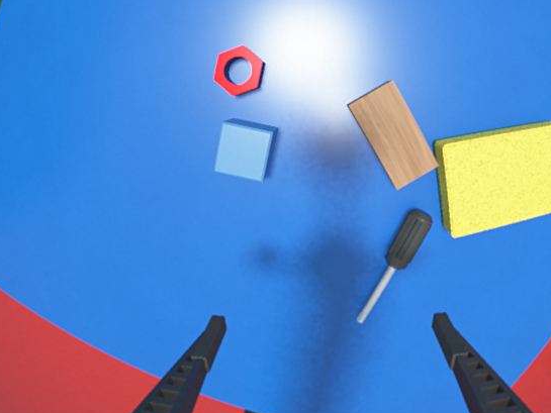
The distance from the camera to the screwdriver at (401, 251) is 252 mm.
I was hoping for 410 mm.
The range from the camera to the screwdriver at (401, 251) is 252 mm.
